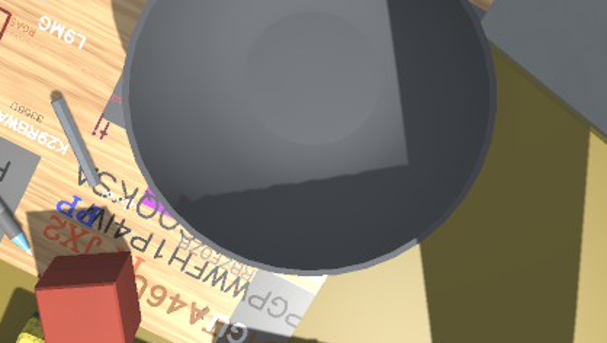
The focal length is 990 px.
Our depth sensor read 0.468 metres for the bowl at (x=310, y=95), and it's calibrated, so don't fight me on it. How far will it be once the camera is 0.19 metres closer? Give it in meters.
0.278 metres
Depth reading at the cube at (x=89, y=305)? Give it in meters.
0.47 metres
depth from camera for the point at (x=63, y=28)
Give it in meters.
0.466 metres
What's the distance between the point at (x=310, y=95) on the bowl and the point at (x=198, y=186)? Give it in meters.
0.068 metres
